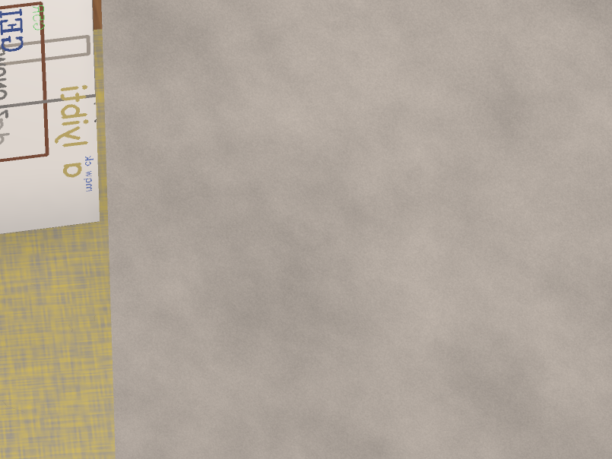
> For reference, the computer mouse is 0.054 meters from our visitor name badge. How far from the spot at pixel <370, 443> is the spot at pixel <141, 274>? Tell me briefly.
0.12 meters or so.
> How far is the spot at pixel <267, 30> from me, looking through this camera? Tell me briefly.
1.8 meters or so.
